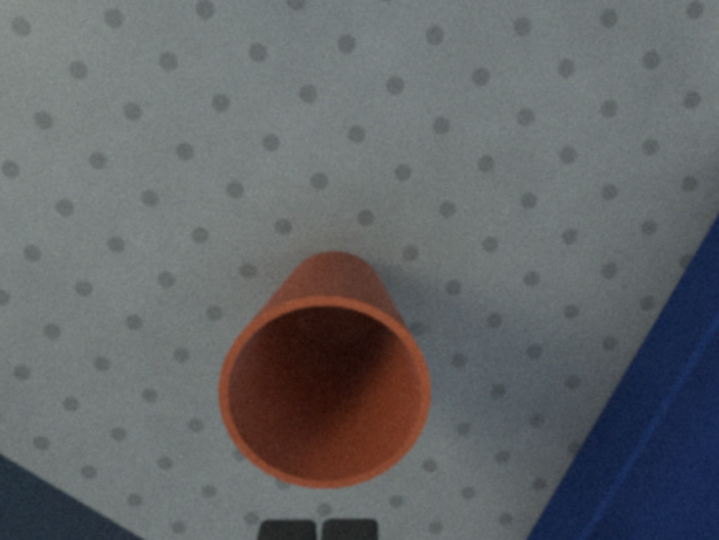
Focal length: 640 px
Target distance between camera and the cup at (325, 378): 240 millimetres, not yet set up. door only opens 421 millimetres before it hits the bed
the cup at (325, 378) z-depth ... 274 millimetres.
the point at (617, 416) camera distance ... 303 millimetres.
